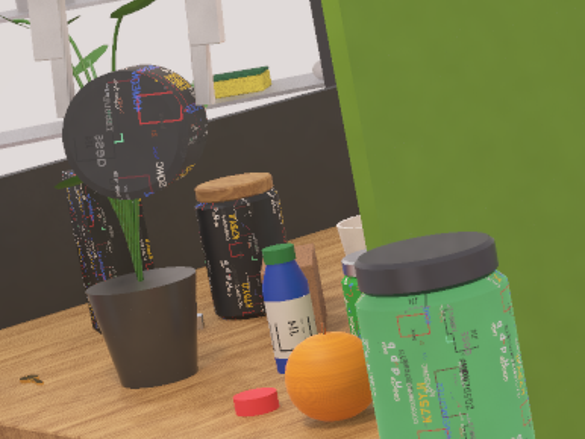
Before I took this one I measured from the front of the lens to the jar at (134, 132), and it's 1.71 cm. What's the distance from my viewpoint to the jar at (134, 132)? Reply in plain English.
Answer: It looks closer to 1.71 meters, so I'd double-check that 1.71 cm.
